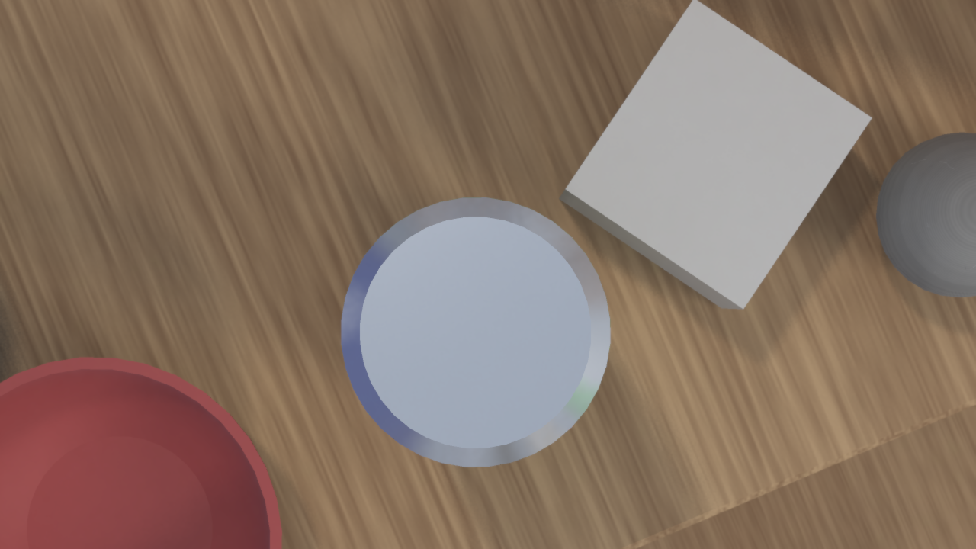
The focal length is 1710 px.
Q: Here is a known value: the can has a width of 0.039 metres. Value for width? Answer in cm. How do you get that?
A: Actual size = 3.9 cm (your figure)
Answer: 3.9 cm
